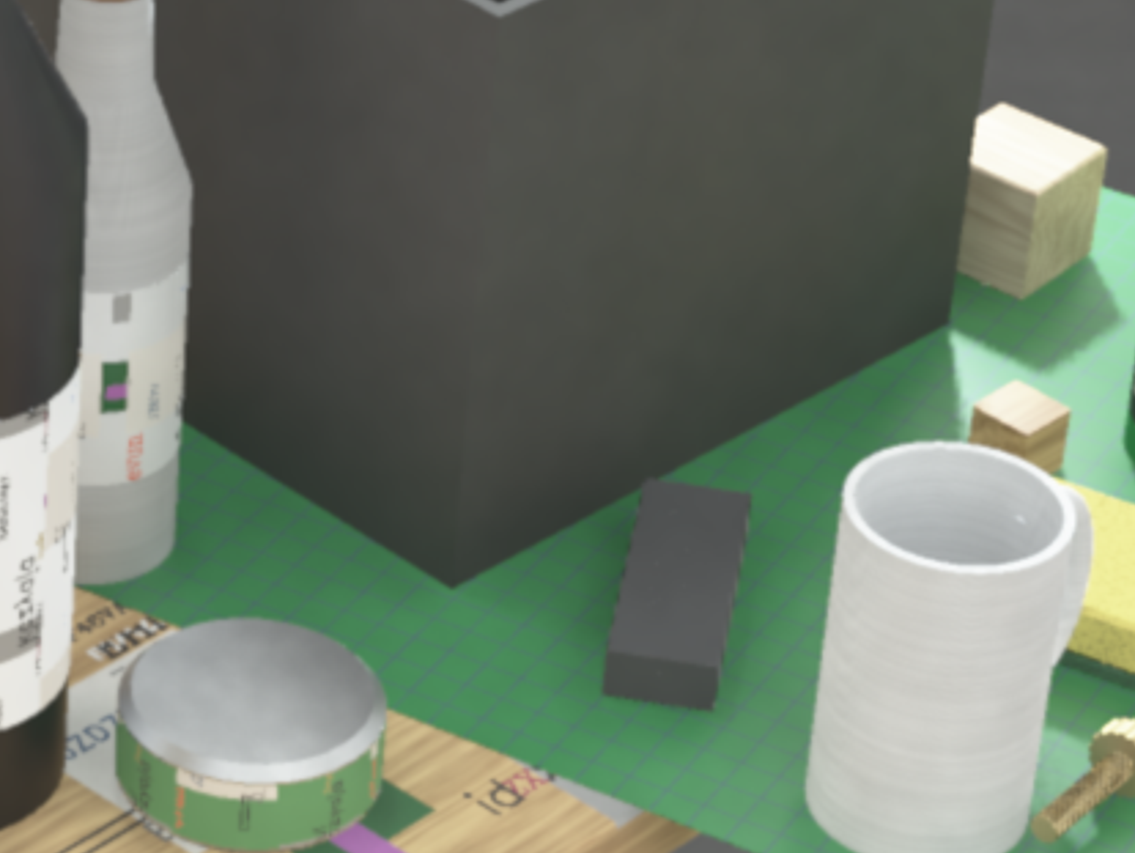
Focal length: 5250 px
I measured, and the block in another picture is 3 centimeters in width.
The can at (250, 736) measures 8 centimeters across.
